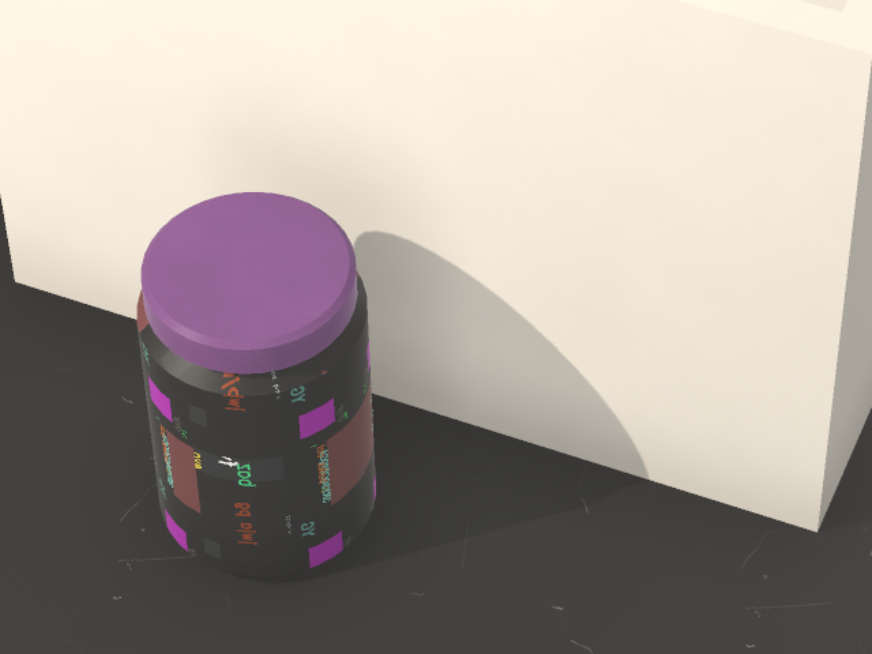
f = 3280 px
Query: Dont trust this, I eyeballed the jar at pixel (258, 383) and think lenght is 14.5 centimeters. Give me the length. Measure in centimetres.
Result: 12.9
